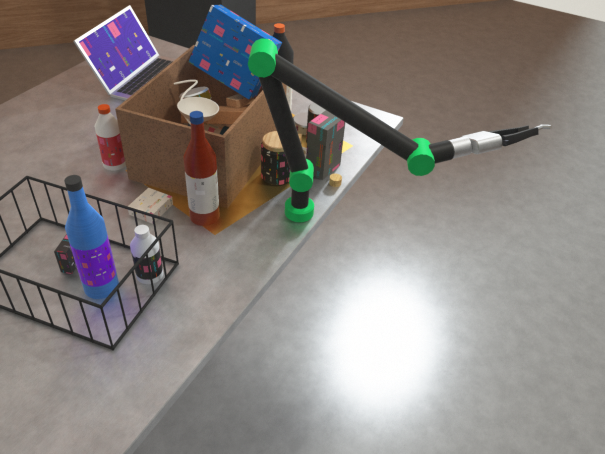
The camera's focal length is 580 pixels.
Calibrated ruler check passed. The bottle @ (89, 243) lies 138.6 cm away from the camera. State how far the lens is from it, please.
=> The answer is 138.6 cm.
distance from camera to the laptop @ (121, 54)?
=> The depth is 232.9 cm.
